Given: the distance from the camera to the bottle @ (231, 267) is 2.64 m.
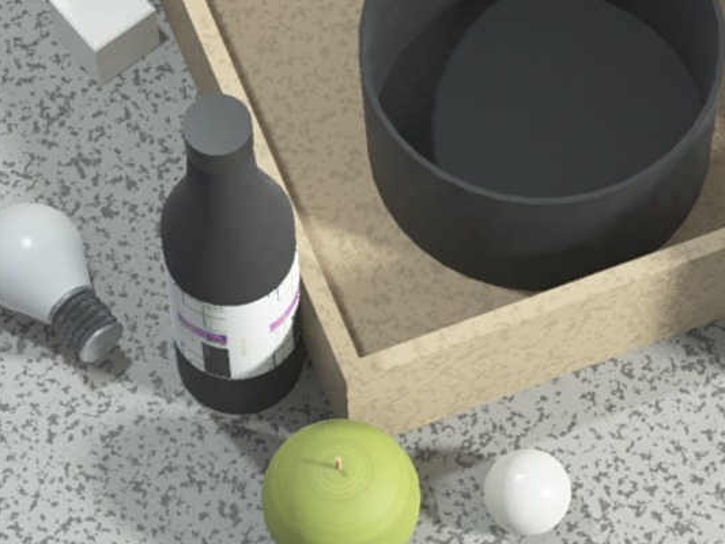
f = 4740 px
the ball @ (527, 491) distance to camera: 2.73 m.
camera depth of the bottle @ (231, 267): 2.64 m.
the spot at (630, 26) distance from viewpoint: 2.91 m.
